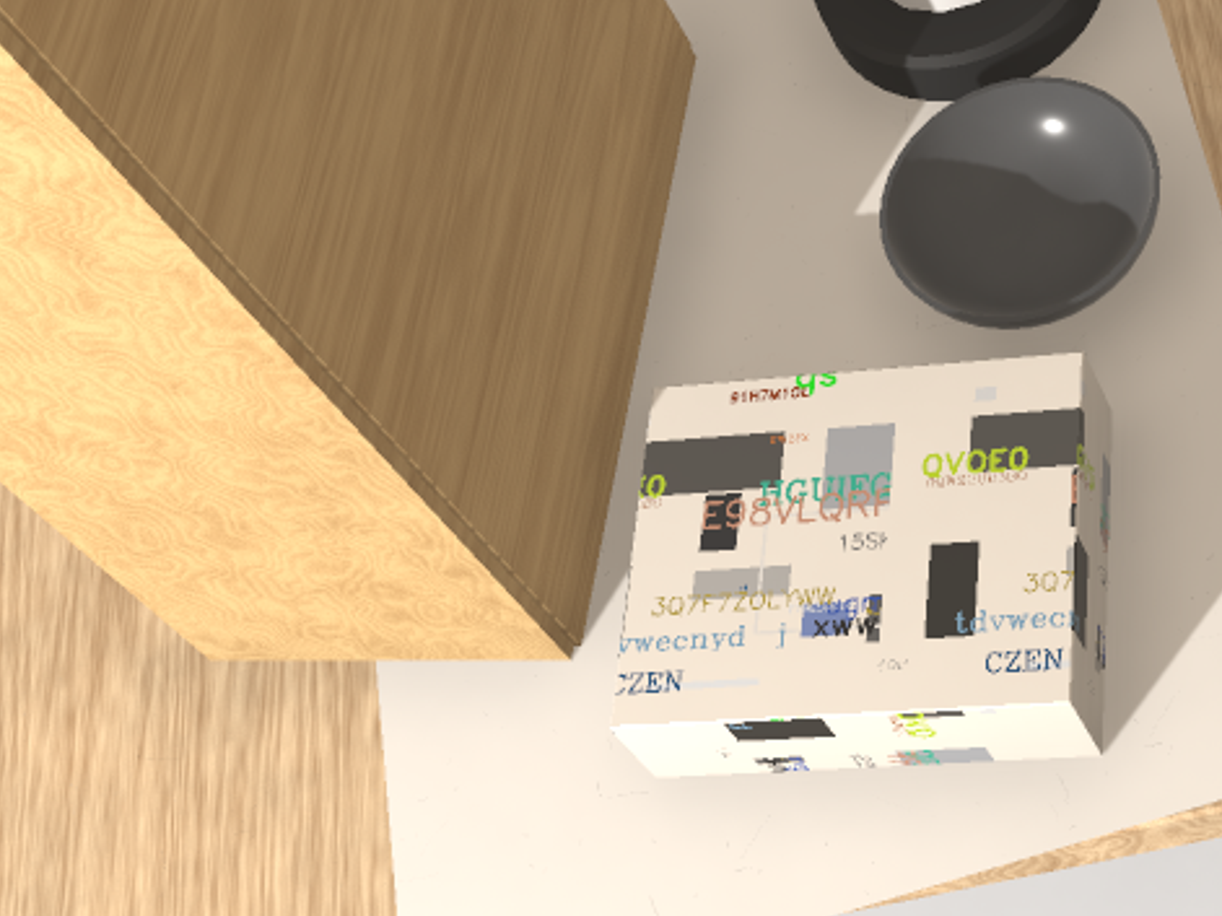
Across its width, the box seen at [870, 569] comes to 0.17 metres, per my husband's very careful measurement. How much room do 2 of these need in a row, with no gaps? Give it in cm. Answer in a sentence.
It works out to 34 cm.
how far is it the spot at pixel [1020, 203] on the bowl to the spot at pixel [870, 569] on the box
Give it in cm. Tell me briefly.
Straight line: 18.4 cm.
